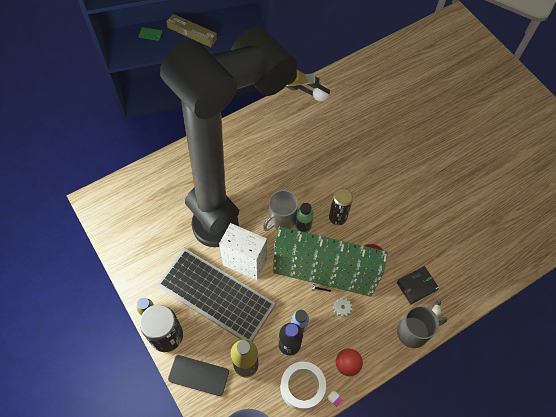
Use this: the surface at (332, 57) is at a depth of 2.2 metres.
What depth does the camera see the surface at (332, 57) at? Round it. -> 2.2 metres from the camera.
